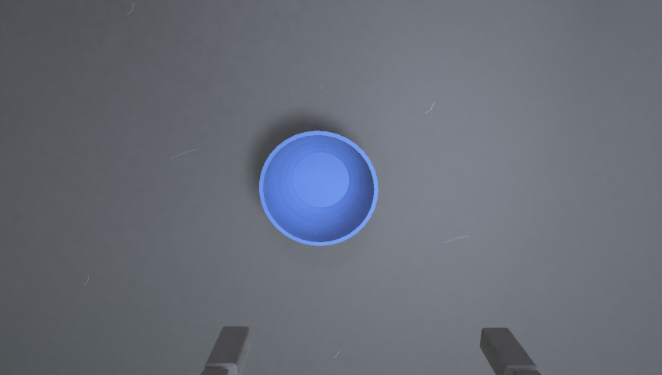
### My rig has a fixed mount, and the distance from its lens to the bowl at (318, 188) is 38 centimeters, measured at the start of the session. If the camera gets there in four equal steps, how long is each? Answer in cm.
9.5 centimeters

